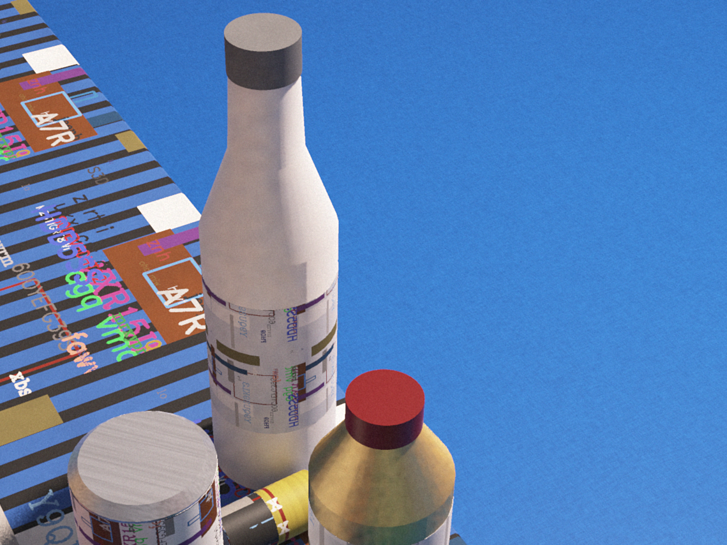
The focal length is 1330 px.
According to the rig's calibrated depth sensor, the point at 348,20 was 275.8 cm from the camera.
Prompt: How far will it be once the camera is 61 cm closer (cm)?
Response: 214.8 cm.

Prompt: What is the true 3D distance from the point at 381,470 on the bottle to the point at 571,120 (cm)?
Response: 200.2 cm.

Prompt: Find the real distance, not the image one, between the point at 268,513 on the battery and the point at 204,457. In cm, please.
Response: 14.2 cm.

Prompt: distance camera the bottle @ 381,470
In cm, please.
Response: 54.5 cm.

